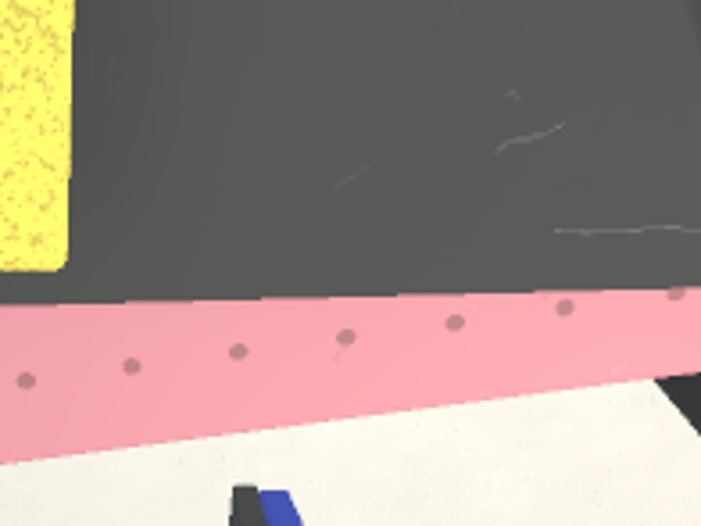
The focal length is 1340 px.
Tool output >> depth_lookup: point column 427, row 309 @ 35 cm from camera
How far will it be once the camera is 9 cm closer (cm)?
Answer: 26
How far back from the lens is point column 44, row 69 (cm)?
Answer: 26.7
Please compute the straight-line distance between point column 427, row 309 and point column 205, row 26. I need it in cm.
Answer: 9.4
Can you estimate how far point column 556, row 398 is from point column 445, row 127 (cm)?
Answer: 103.7
